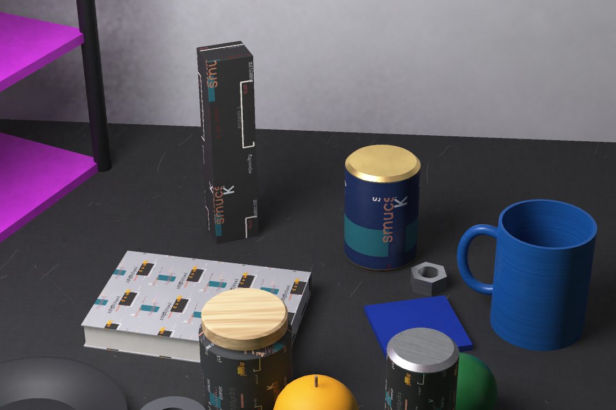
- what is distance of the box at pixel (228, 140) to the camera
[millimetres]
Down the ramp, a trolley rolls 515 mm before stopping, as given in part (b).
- 1207 mm
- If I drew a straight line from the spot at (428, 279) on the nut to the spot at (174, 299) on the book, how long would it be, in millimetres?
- 247 mm
